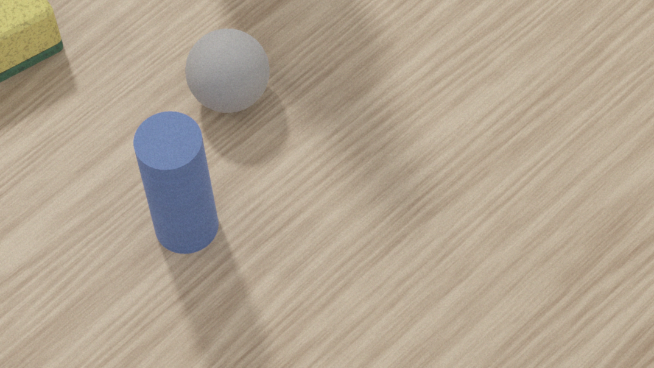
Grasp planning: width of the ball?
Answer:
approximately 3.9 centimetres
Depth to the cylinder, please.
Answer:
approximately 81.5 centimetres
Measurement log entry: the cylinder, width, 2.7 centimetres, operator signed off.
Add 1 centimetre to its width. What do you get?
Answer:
3.7 centimetres
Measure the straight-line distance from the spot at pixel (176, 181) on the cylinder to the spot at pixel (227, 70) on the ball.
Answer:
approximately 7.7 centimetres
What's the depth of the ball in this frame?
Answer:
approximately 82.5 centimetres
